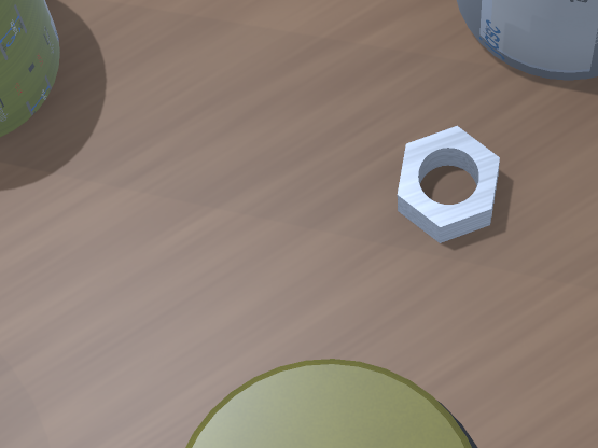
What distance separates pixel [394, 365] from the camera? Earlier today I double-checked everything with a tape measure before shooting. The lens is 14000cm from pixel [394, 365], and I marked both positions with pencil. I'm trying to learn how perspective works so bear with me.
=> I think there's been a mix-up: it looks like 71cm, not 14000cm.
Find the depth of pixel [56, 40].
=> 74.2cm
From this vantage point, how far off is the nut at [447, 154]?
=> 72.3cm
